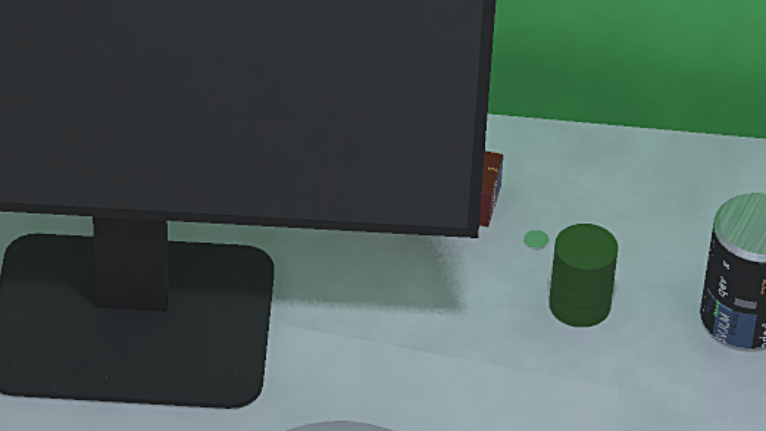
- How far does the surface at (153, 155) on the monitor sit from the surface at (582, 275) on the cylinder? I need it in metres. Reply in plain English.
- My estimate is 0.36 meters.
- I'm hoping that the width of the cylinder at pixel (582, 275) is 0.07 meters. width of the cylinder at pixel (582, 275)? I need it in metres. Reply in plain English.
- It measures about 0.05 meters.
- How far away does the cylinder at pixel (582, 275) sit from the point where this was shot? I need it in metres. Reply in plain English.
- Depth: 2.5 meters.
